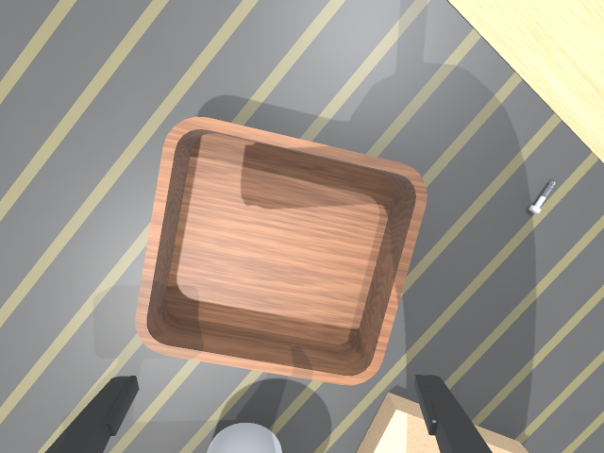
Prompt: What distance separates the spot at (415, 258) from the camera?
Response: ~11.8 inches

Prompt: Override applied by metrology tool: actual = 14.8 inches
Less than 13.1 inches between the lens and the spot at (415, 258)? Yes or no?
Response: no

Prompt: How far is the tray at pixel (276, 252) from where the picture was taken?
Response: ~14.2 inches

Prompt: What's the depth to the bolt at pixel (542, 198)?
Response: ~14.4 inches

